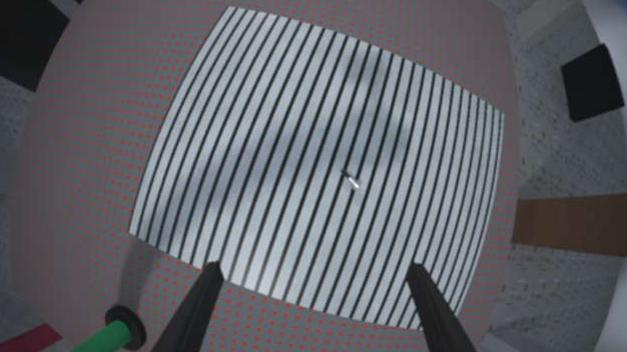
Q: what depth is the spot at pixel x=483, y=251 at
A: 14.3 inches.
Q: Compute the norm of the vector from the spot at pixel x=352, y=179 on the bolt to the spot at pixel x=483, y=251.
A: 11.4 inches or so.
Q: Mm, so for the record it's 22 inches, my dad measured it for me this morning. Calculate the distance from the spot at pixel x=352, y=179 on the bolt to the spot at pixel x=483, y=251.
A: You said it's 22 inches.
